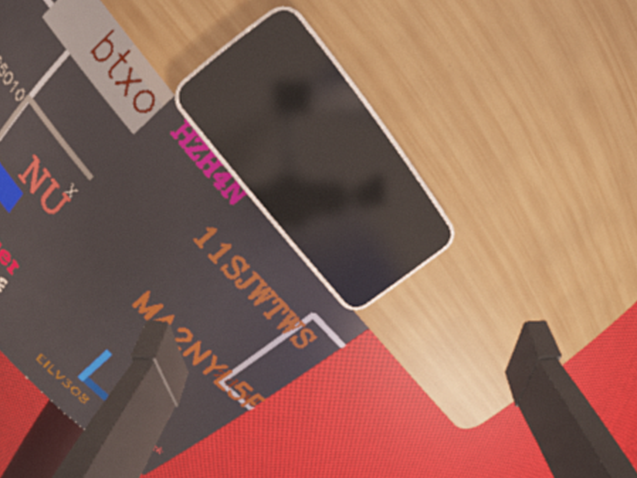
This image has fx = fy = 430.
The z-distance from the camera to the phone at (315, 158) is 0.211 m.
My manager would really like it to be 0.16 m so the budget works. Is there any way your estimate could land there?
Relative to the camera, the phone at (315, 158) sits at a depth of 0.211 m.
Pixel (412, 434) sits 1.081 m from the camera.
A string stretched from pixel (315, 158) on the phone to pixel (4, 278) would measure 0.218 m.
